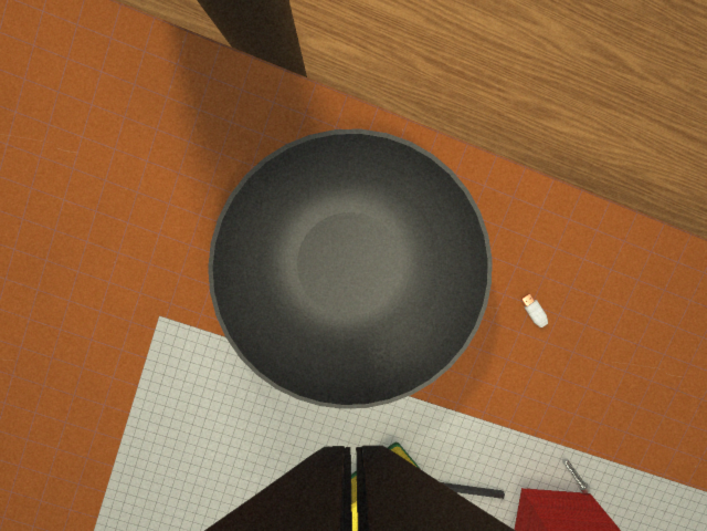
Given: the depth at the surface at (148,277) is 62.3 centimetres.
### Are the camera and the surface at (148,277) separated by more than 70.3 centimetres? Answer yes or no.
No.

